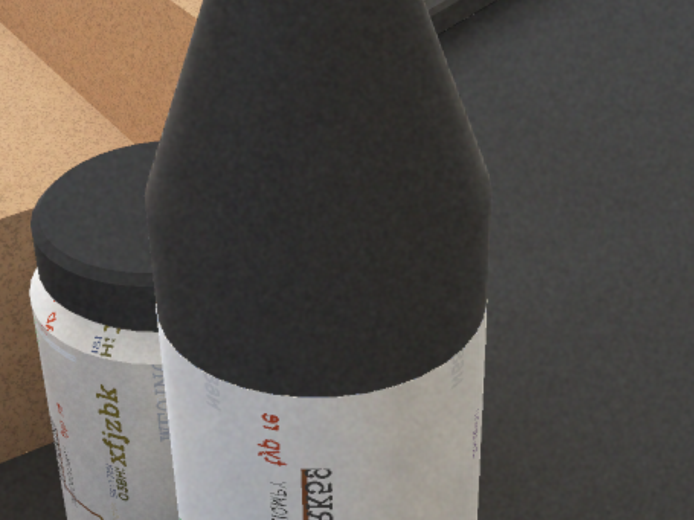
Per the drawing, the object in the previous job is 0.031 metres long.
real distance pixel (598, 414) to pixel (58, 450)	0.156 metres.
